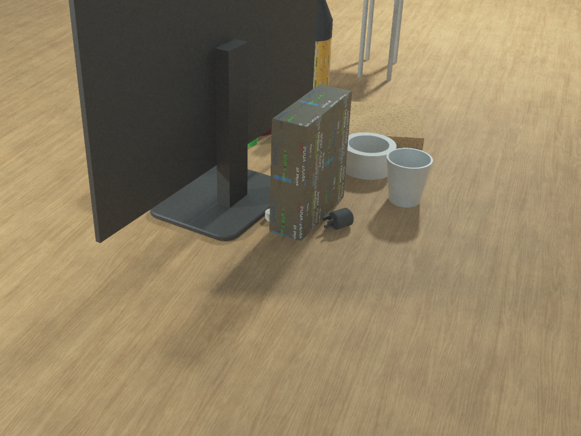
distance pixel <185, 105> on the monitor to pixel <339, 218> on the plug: 306mm
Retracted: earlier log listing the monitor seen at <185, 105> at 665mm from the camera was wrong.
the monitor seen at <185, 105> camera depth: 1144mm
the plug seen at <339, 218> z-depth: 1248mm
